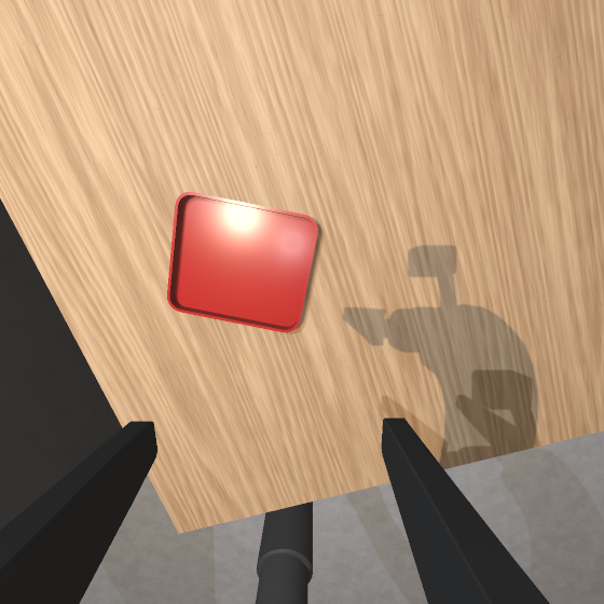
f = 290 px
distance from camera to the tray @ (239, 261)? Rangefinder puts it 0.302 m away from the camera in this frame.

0.302 m

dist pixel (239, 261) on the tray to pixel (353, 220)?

approximately 0.122 m

